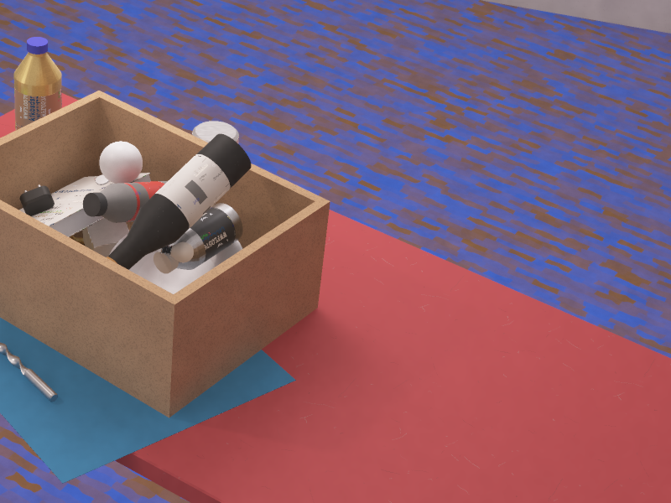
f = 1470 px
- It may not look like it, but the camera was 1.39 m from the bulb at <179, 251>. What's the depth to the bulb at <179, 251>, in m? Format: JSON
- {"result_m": 1.39}
